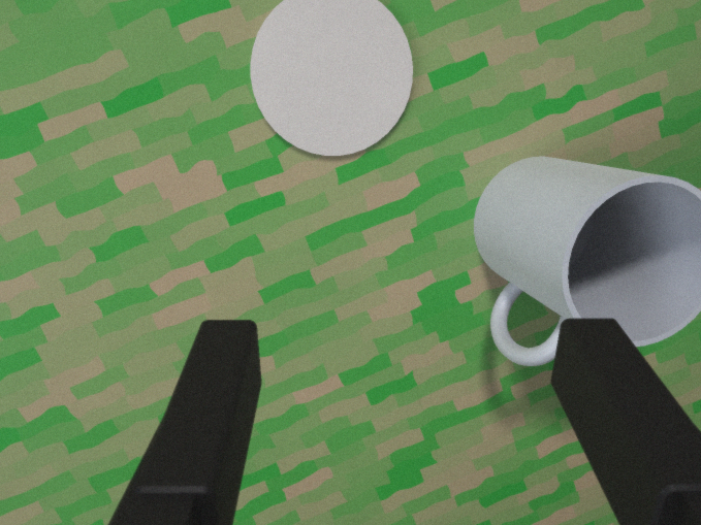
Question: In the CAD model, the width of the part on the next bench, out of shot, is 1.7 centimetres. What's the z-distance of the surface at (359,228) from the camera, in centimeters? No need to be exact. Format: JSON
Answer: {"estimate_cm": 38}

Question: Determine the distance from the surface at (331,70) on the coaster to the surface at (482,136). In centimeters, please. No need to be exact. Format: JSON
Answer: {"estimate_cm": 10}

